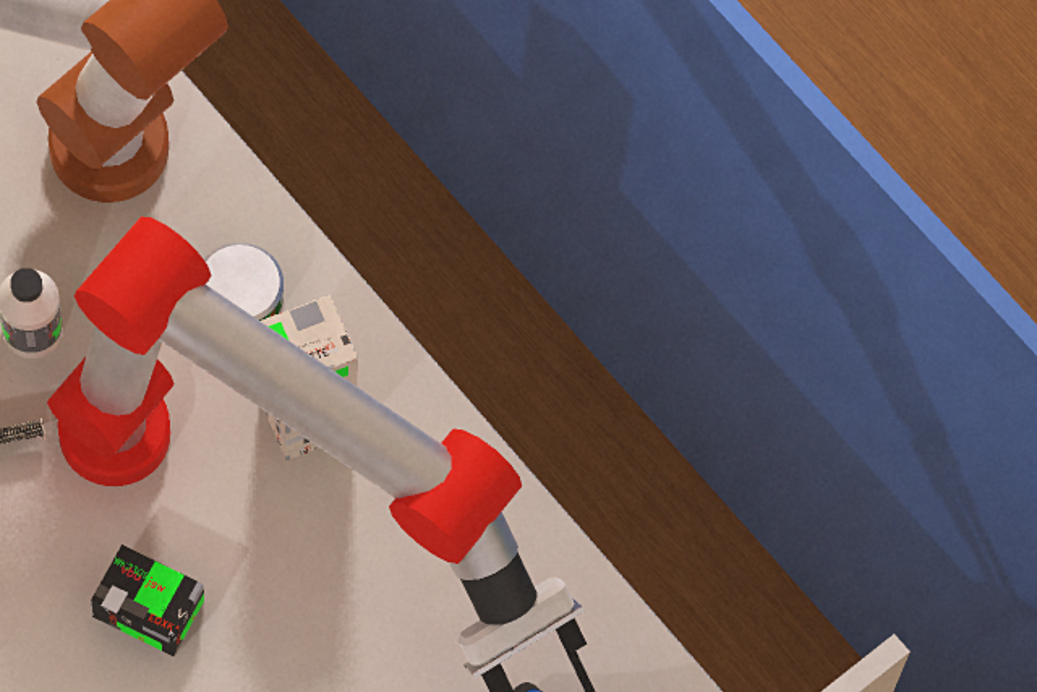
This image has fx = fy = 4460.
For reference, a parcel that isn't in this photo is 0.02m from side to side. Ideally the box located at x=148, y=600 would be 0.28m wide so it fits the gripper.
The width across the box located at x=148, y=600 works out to 0.09m.
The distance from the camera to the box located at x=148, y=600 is 4.16m.
